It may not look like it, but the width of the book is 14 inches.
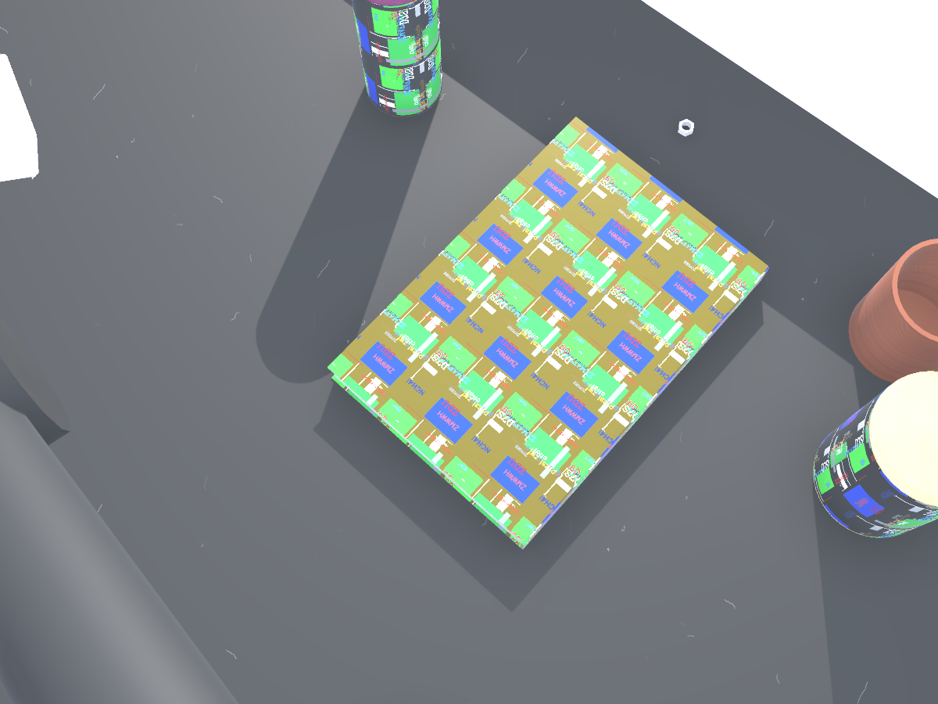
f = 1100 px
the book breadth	14 inches
